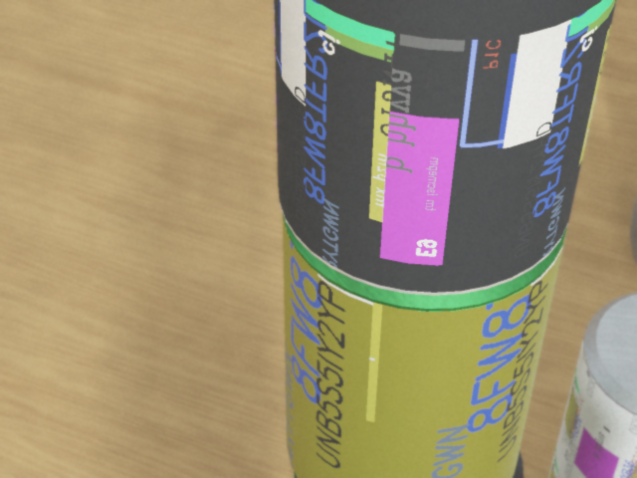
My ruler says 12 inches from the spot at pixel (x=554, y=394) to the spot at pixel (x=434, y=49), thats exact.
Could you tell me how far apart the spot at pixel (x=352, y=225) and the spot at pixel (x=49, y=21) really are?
18.3 inches

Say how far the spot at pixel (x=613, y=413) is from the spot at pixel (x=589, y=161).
9.3 inches

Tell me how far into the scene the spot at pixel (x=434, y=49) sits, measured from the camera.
The depth is 7.2 inches.

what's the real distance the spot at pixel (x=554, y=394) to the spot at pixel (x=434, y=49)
I'll go with the given 12 inches.

